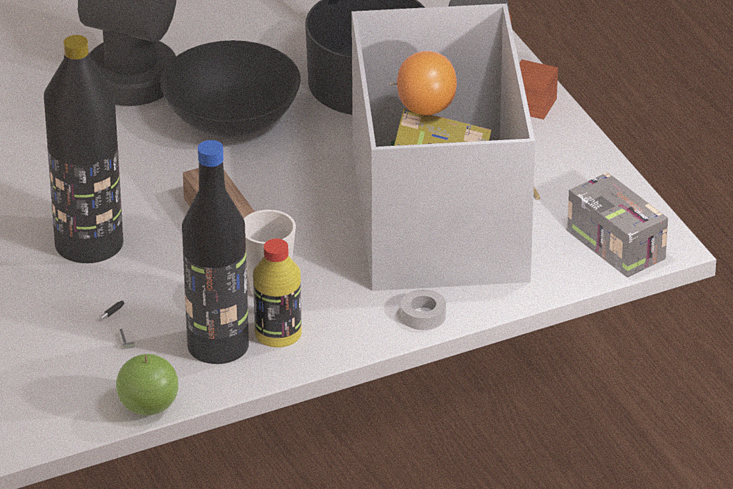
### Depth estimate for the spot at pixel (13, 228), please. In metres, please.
Approx. 4.5 meters

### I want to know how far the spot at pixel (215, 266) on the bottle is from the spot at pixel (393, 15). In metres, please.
Approx. 0.49 meters

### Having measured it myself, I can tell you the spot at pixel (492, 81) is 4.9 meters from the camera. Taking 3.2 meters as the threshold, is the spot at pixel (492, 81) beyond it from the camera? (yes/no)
Yes

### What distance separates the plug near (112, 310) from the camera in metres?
Approx. 4.67 meters

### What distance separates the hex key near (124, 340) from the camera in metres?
Approx. 4.62 meters

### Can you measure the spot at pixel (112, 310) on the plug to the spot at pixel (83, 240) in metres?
Approx. 0.12 meters

